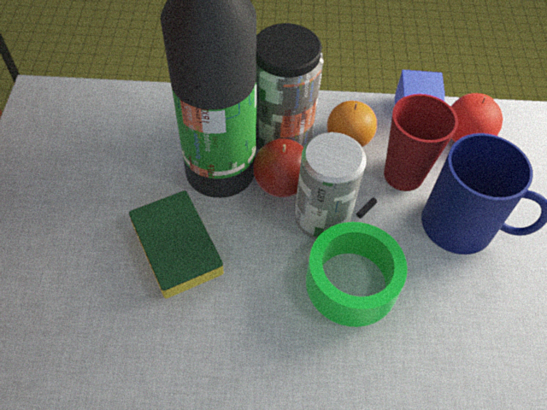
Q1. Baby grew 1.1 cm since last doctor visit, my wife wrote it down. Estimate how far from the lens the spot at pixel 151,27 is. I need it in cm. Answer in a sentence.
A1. The camera is 224.7 cm from the spot at pixel 151,27.

